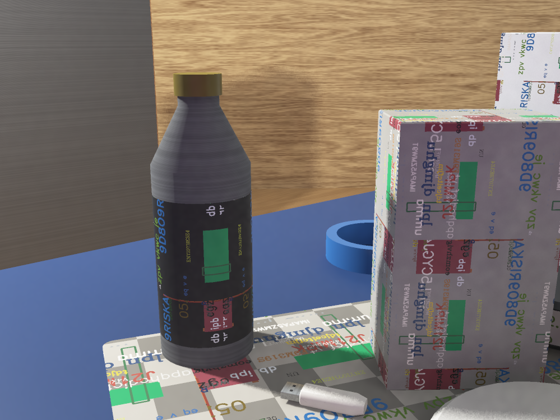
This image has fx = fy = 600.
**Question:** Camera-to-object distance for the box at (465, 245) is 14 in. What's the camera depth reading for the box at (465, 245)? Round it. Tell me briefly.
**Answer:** The box at (465, 245) is at a depth of 14 in.

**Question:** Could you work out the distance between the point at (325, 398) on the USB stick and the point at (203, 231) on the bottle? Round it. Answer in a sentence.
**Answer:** Measured point to point, the point at (325, 398) on the USB stick and the point at (203, 231) on the bottle are 5 in apart.

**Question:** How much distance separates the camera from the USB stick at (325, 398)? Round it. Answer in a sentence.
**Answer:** The scene depth at the USB stick at (325, 398) is 14 in.

